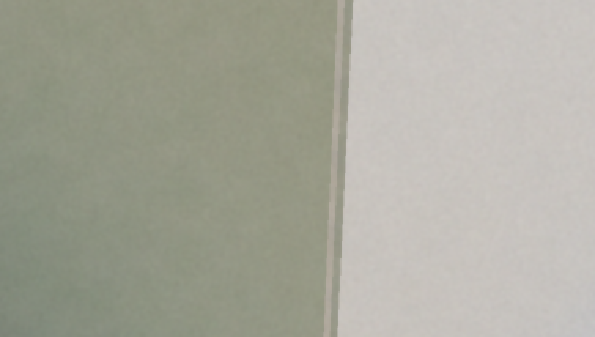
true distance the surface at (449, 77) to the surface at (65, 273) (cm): 18.9
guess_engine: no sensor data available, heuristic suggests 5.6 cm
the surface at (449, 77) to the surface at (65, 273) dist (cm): 18.9
